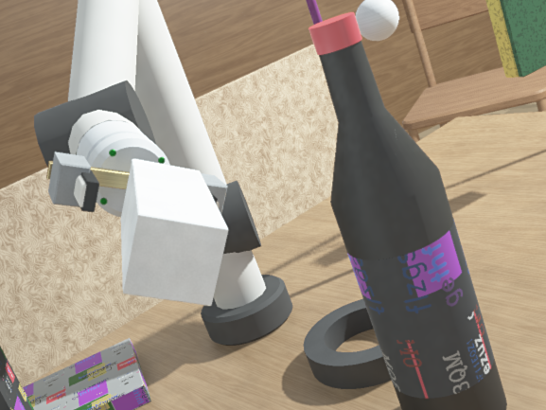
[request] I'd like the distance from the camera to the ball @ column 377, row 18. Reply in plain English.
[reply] Maybe 30.8 inches.
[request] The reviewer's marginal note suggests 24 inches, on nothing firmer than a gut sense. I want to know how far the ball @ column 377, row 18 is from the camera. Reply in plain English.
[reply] About 30.8 inches from the camera.
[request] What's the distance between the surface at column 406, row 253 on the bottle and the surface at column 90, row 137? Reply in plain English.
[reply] Around 9.5 inches.
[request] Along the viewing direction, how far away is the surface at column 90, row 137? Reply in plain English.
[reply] Looks like 21.2 inches.
